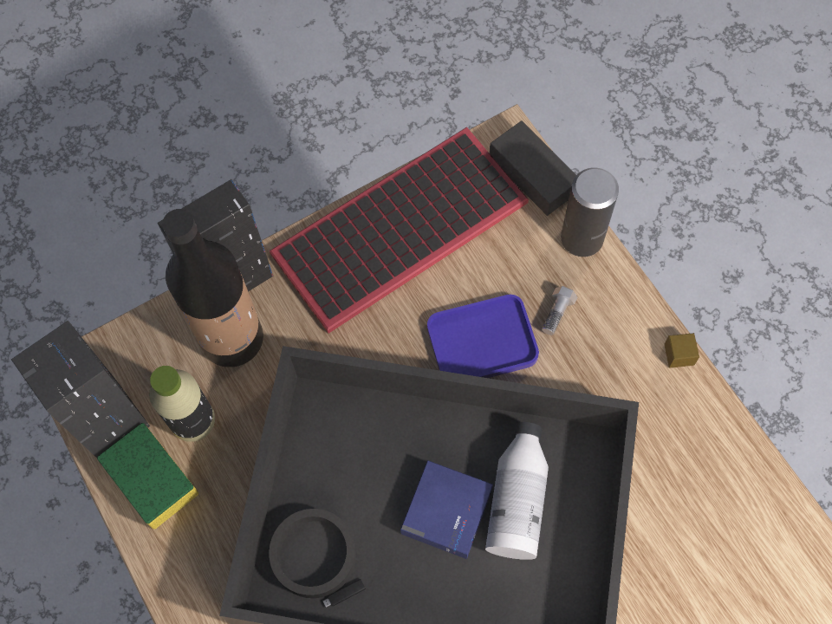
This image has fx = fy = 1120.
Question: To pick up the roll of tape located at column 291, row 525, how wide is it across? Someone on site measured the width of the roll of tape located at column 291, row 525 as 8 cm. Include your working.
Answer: Actual span = 8.0 cm (given)
There's nothing to calculate: the width is 8.0 cm.
